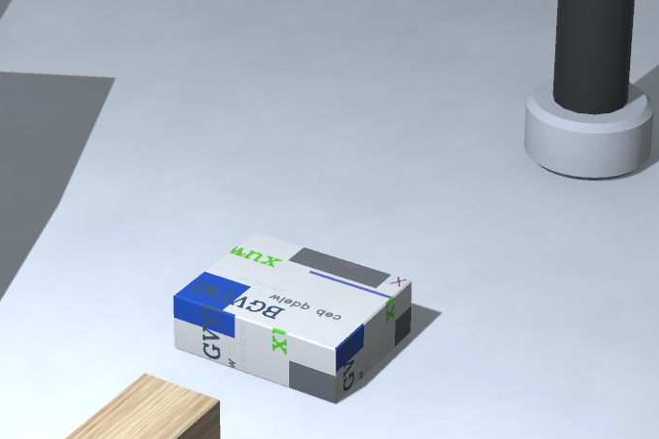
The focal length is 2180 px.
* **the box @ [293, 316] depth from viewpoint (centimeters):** 101.2
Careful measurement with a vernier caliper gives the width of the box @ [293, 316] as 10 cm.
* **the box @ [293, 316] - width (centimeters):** 10
